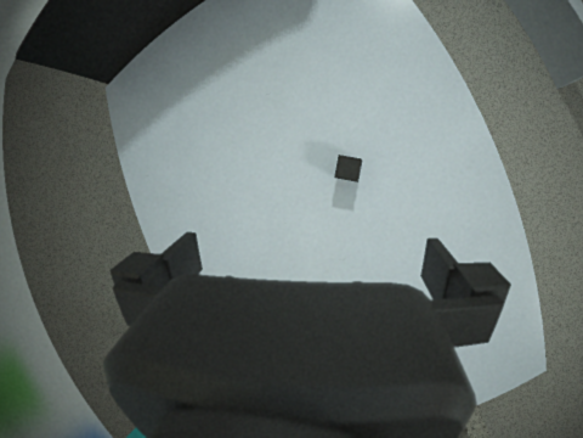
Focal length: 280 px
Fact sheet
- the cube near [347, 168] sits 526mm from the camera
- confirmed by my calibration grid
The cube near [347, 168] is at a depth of 526mm.
